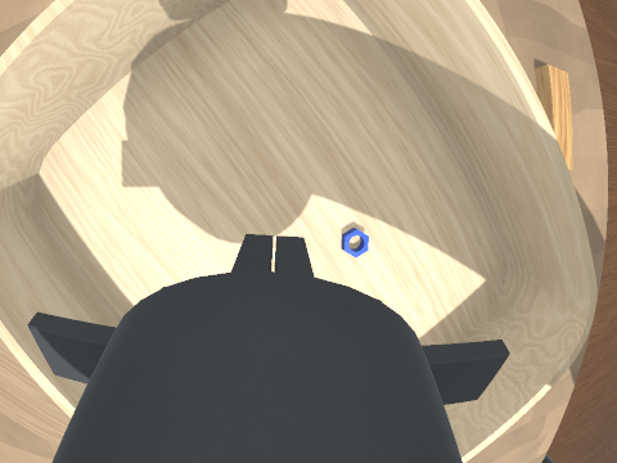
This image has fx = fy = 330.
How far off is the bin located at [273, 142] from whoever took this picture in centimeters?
16 cm
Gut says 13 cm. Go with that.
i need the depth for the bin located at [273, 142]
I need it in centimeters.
16 cm
